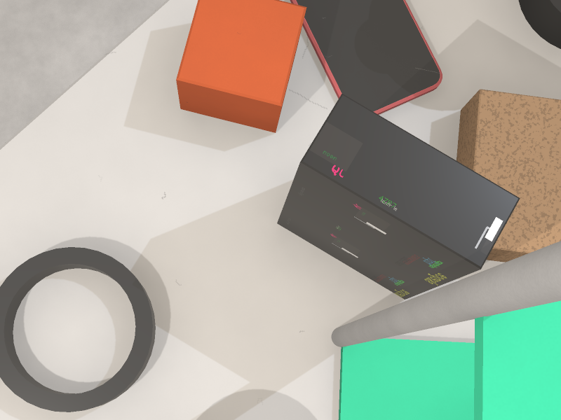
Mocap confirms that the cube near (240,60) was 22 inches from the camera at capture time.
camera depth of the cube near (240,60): 22 inches
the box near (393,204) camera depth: 16.9 inches
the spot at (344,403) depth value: 22.9 inches
